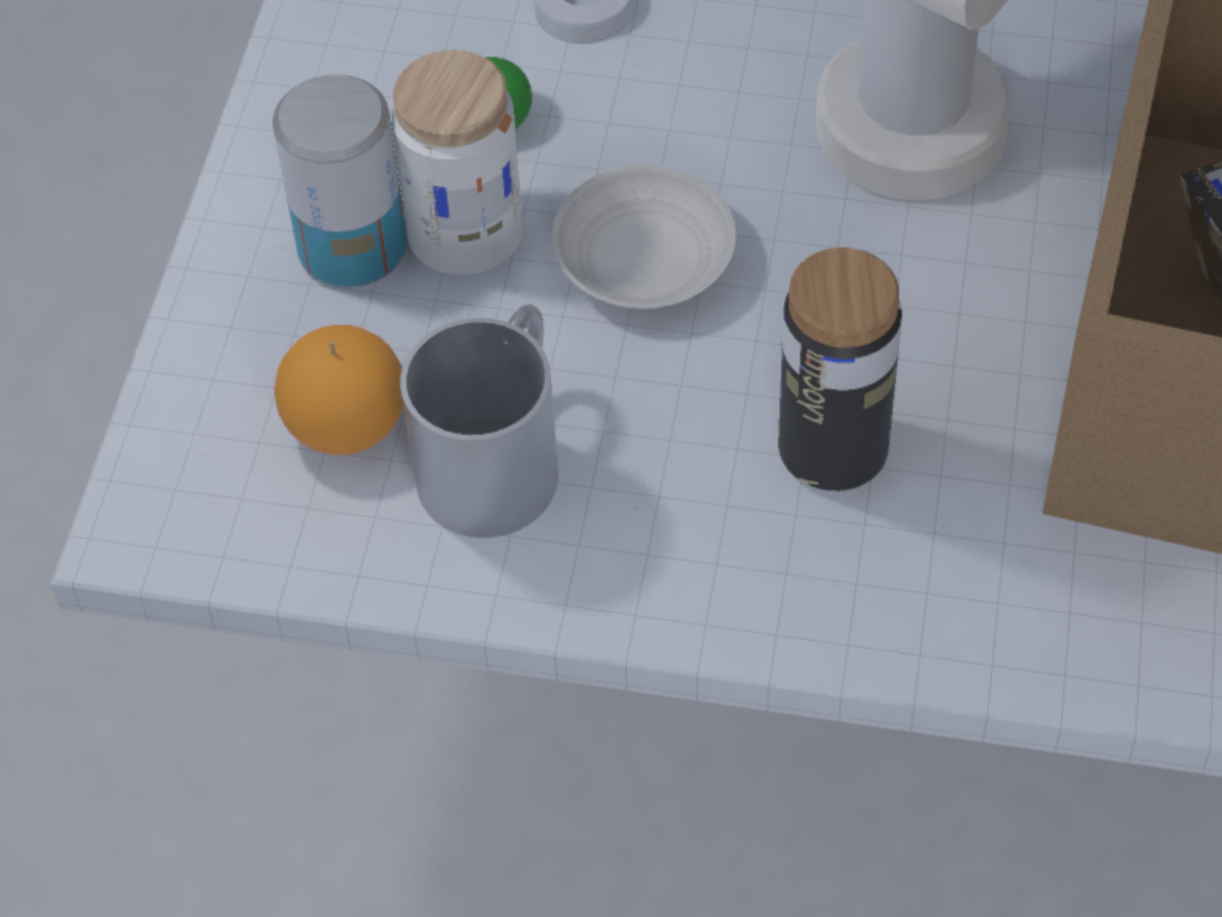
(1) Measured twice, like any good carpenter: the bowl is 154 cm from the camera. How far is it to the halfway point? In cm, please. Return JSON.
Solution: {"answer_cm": 77}
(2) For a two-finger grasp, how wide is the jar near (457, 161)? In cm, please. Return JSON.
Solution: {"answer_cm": 7}
